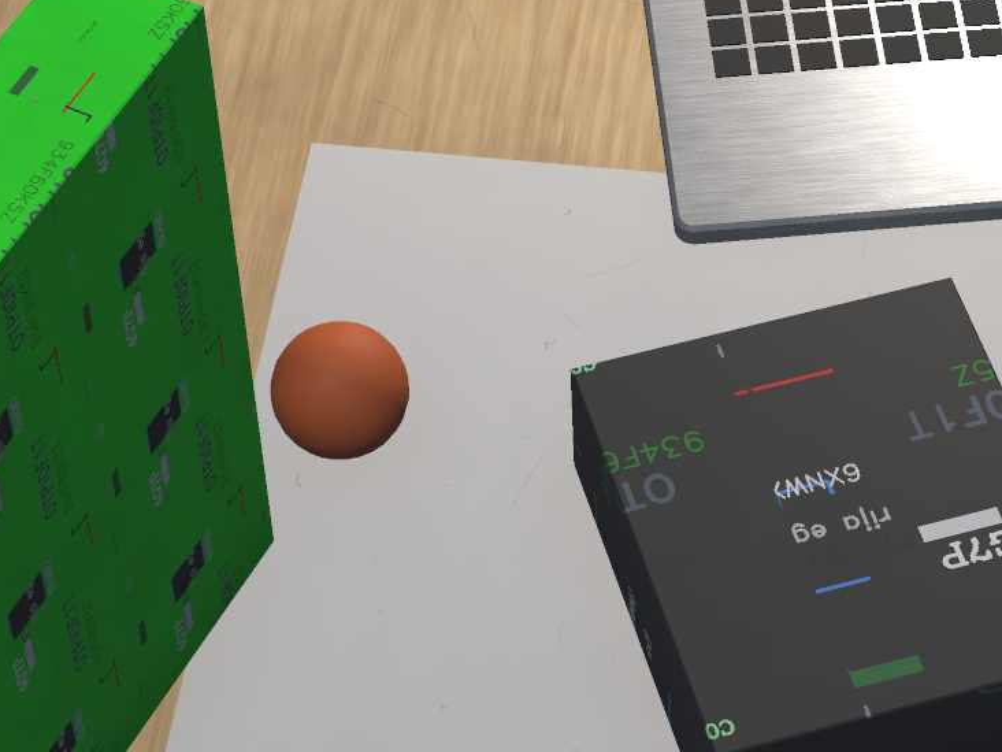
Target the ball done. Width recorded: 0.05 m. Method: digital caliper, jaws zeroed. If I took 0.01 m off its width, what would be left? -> 0.04 m.
